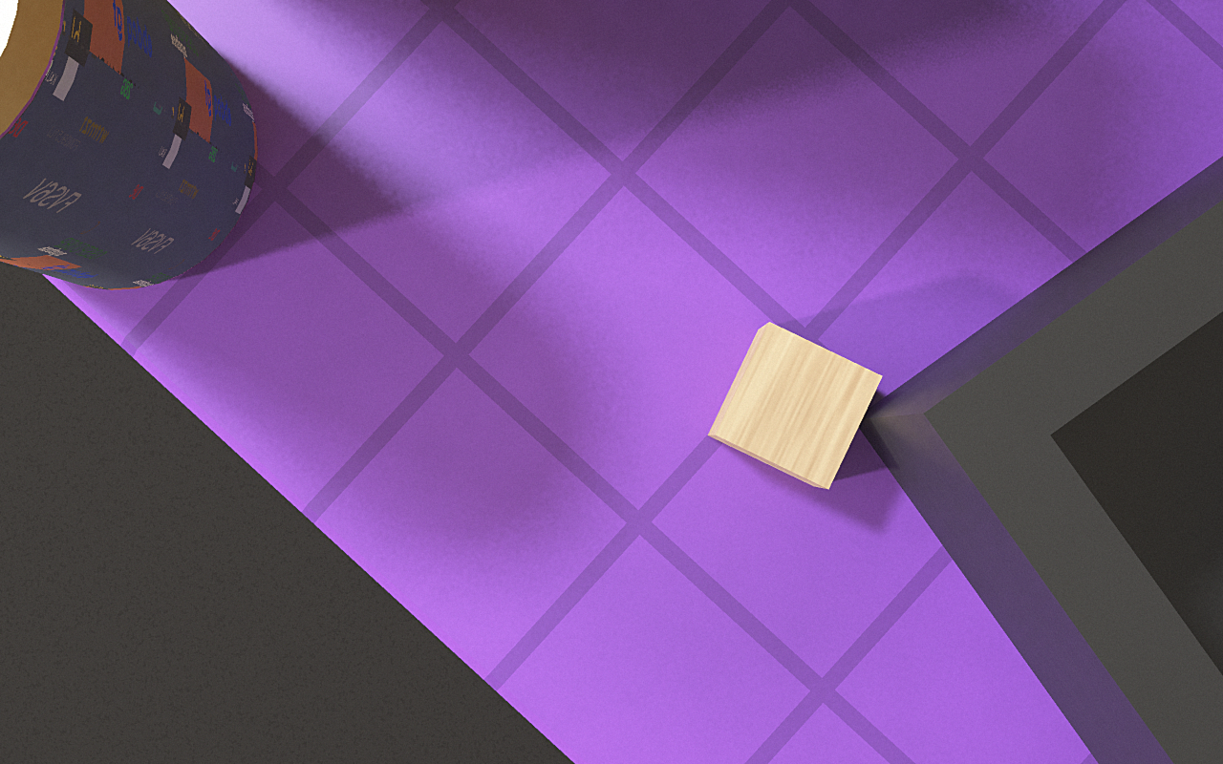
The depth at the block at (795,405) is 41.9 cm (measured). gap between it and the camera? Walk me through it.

Distance = 41.9 cm (your figure)
So the depth is 41.9 cm.
